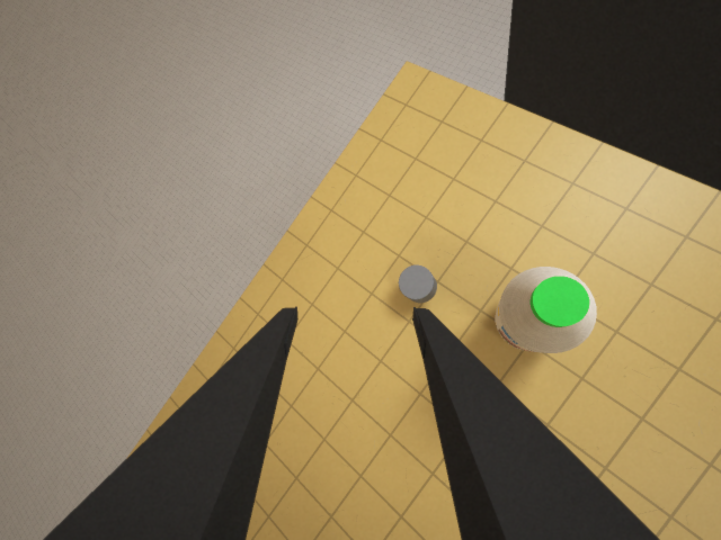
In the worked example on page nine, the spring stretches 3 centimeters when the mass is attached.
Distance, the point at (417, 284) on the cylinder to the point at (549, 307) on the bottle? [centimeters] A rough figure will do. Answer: About 17 centimeters.
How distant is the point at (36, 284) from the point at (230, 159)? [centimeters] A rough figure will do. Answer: About 136 centimeters.
